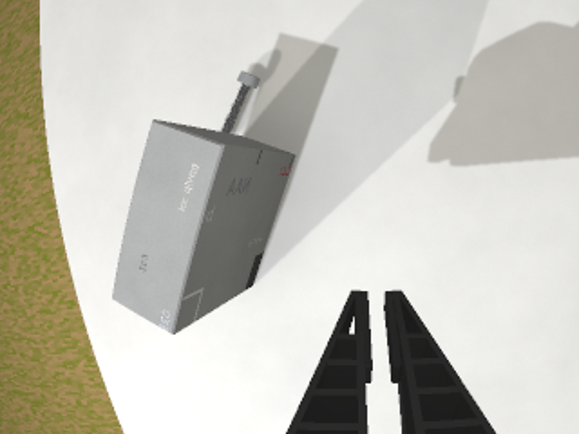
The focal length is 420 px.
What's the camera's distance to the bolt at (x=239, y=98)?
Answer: That's 8.5 inches.
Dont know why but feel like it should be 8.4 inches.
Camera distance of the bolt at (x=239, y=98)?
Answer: 8.5 inches.
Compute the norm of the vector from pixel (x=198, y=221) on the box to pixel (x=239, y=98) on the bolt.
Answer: I get 3.7 inches.
